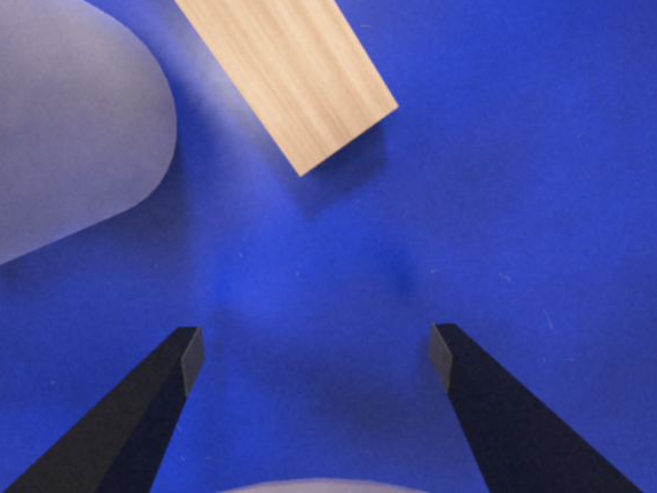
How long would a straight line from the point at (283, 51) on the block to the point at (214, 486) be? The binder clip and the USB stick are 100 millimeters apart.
187 millimeters

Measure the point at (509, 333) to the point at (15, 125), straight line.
173 millimeters

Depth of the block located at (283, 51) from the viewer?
102 millimeters

